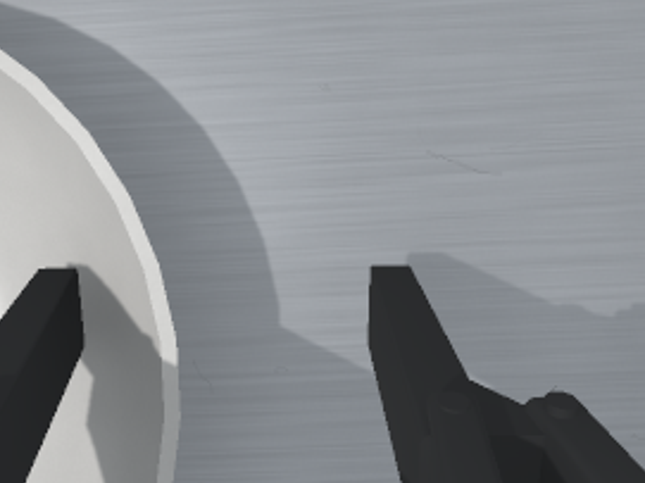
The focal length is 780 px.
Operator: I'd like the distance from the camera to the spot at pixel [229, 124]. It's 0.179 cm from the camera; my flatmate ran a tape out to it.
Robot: About 0.179 m, going by the photo. Is 0.179 cm a typo?
